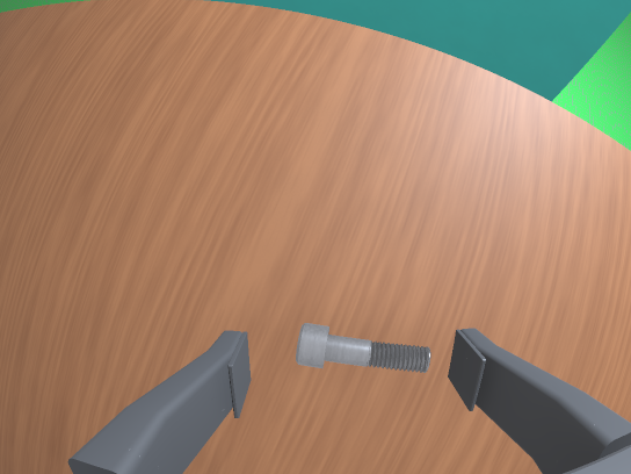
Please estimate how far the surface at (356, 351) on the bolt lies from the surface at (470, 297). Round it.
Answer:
6 cm
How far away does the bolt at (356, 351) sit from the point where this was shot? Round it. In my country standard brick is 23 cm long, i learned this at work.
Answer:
14 cm
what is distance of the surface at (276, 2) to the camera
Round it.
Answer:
58 cm
